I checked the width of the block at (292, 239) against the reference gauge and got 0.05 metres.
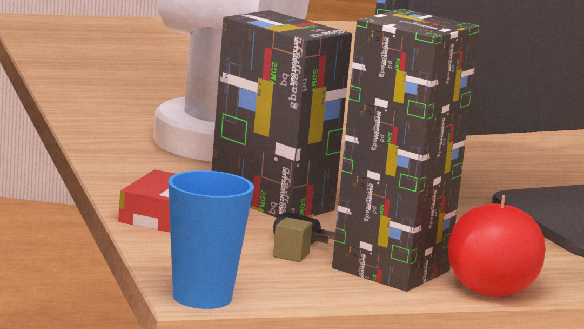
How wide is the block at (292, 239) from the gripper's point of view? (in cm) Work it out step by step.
Real size = 5.0 cm, as given
No estimate is needed, so the answer is 5.0 cm.
